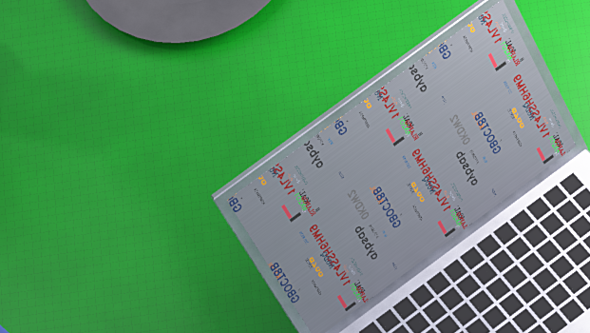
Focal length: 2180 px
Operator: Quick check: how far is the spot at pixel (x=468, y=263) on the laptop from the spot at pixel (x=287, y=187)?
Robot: around 0.2 metres
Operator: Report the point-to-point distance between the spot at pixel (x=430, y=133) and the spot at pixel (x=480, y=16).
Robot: around 0.1 metres
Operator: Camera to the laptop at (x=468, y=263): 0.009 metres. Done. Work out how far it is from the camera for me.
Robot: 0.009 metres can't be right. It looks like about 2 metres.
